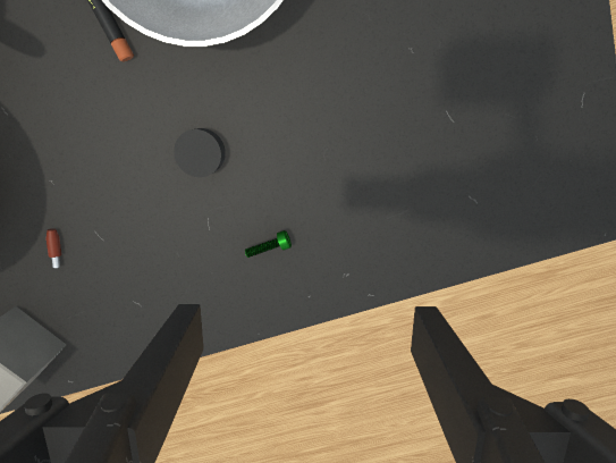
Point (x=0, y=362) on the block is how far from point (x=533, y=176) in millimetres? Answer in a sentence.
I'd say 438 millimeters.
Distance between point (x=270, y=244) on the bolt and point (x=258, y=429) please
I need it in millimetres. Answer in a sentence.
It comes to 1177 millimeters.
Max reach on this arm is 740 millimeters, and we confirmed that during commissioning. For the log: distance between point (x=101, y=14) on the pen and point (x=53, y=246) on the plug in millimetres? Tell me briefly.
Around 184 millimeters, point to point.
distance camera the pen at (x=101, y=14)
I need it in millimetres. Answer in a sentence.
That's 276 millimeters.
